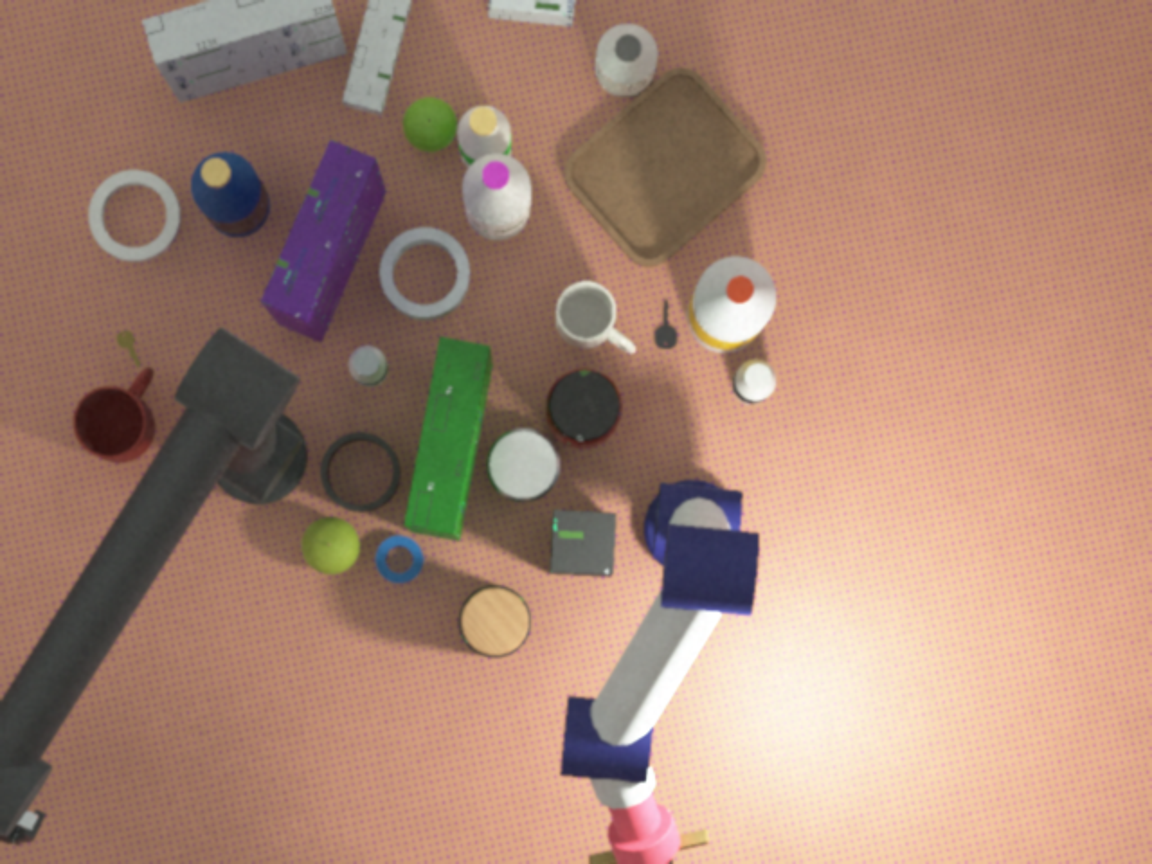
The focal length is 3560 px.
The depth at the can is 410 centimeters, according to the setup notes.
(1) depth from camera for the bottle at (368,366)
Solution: The depth is 405 centimeters.
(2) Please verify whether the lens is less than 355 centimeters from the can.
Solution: No
